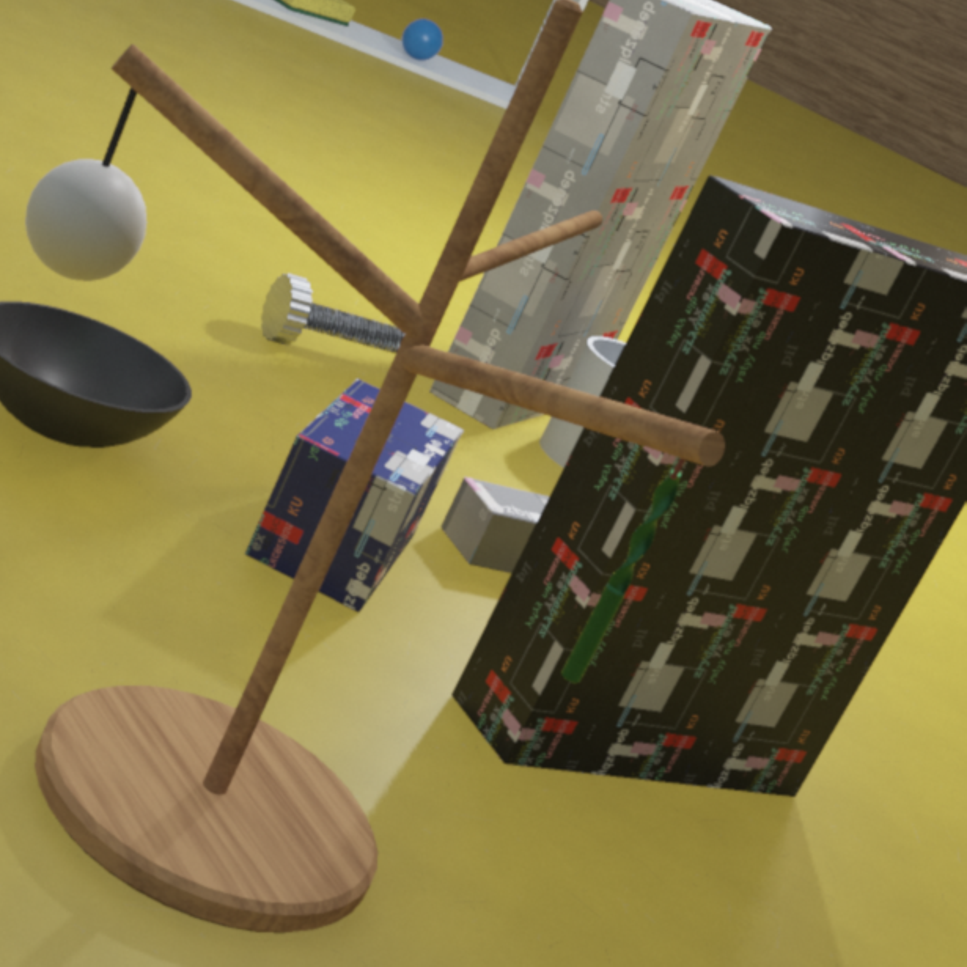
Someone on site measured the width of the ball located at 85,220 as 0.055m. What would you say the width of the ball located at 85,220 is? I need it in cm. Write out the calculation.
Actual span = 5.5 cm (from the question)
There's nothing to calculate: the width is 5.5 cm.
